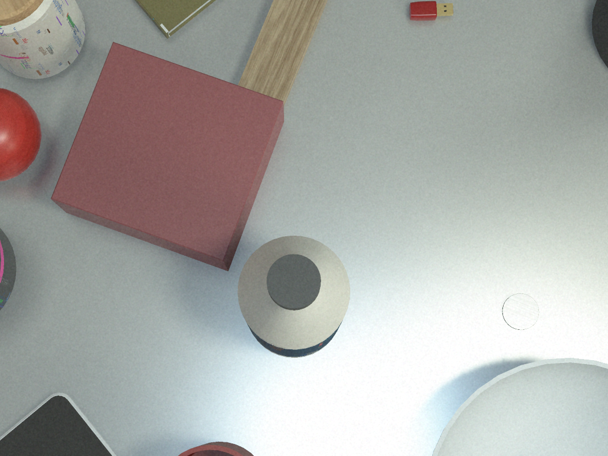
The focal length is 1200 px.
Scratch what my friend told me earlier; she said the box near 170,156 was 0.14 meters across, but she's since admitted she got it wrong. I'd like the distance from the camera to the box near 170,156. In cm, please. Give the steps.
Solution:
True size ≈ 12.8 cm
Endpoints: (81, 123), (259, 187)
Size in pixels = √((259 - 81)² + (187 - 123)²) = 189 px
Depth = focal length · true size / size in pixels = 1200 · 12.8 / 189 = 81.3 cm
